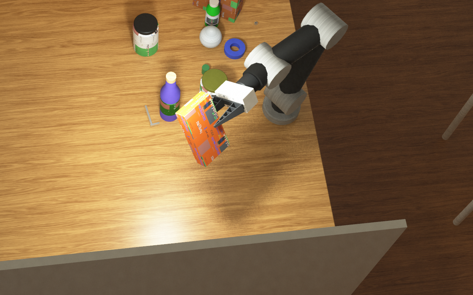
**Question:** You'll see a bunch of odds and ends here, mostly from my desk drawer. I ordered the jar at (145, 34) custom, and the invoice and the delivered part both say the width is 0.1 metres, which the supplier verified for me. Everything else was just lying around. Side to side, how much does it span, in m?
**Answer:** 0.1 metres

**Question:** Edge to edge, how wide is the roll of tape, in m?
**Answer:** 0.09 metres

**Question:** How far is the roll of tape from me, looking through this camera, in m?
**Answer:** 3.46 metres

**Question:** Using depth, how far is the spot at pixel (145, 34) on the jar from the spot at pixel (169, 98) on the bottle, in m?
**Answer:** 0.31 metres

